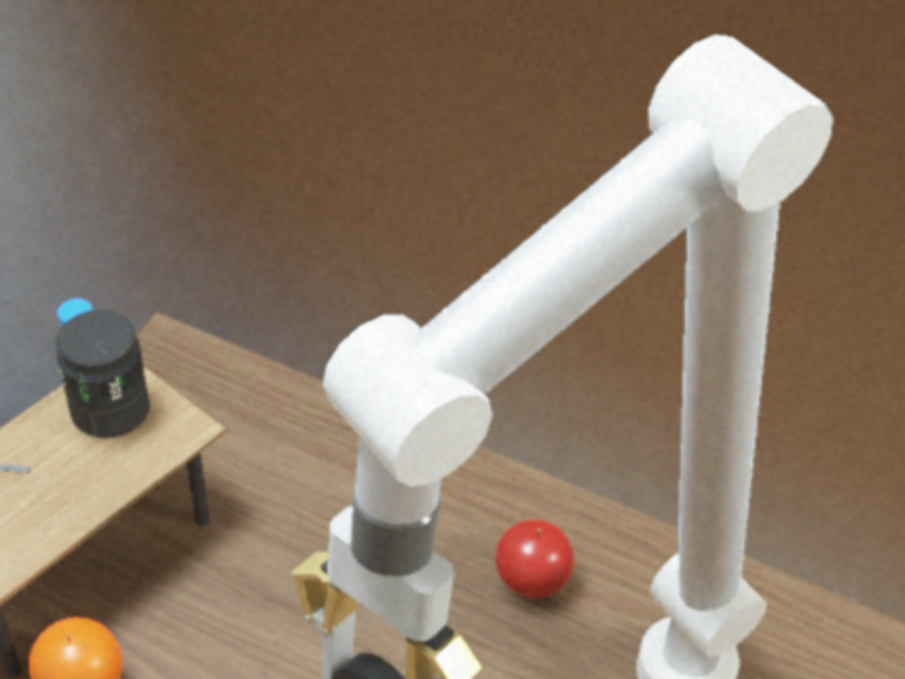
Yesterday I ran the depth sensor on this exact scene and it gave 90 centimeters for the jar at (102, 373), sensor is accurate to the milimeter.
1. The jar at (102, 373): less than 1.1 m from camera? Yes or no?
Yes.
